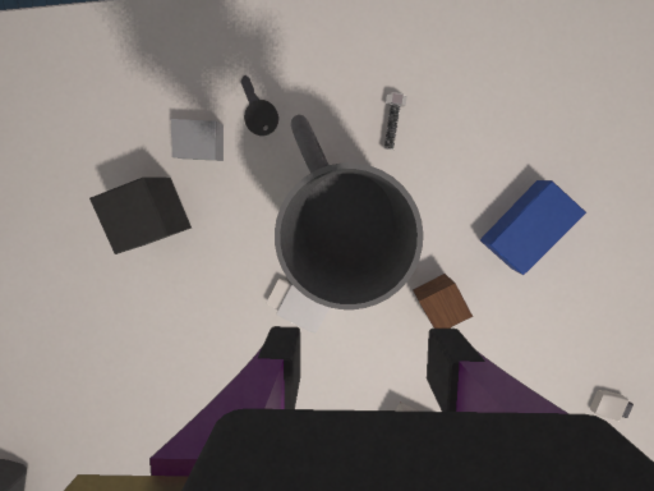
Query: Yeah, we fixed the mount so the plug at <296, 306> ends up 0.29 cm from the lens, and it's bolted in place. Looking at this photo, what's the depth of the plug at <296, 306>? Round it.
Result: Roughly 29 cm. The 0.29 cm figure must have the wrong number or unit.
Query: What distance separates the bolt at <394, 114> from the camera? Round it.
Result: about 26 cm
